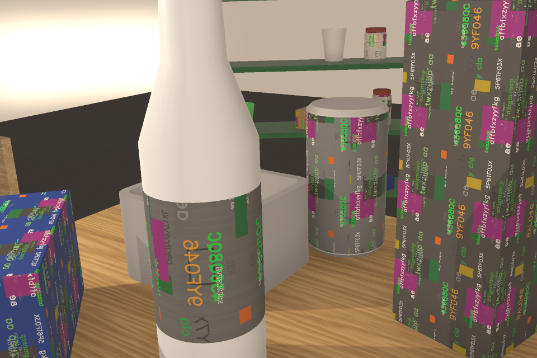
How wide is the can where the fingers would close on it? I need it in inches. Roughly 2.5 inches.
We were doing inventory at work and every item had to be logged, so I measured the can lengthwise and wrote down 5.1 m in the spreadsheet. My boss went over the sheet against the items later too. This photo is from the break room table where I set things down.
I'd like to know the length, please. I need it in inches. That 5.1 m doesn't fit this picture. I'd estimate 5.1 inches.
